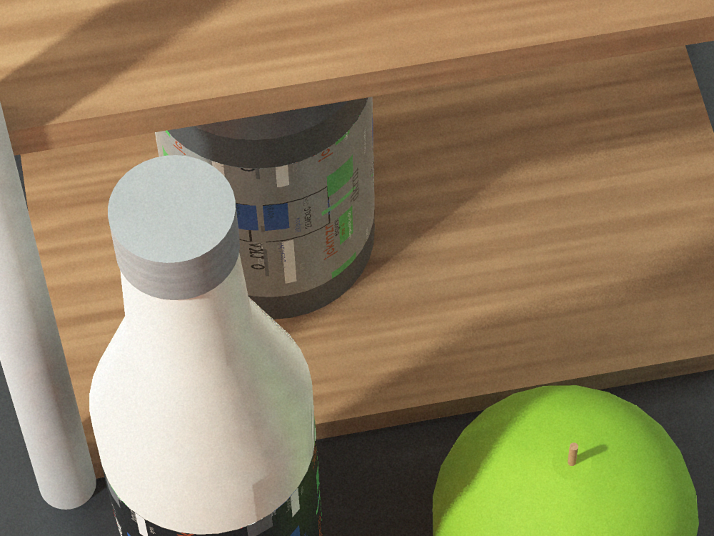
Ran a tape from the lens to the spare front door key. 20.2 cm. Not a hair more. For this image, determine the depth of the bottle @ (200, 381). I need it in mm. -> roughly 588 millimeters
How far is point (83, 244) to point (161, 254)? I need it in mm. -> roughly 266 millimeters
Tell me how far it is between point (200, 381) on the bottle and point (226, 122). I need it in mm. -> roughly 129 millimeters
